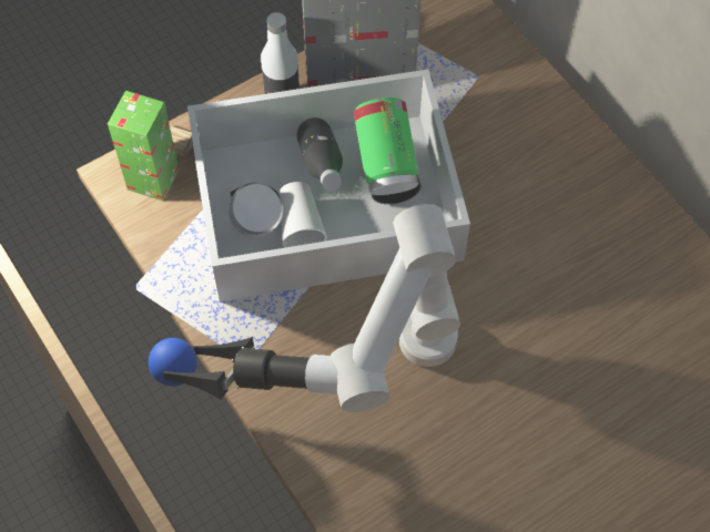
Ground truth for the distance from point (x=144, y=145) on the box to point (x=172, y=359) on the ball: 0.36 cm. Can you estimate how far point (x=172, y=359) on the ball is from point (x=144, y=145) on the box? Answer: That 0.36 cm doesn't fit this picture. I'd estimate 0.36 m.
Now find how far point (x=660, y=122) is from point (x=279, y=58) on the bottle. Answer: approx. 0.64 m
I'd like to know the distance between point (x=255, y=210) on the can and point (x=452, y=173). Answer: approx. 0.32 m
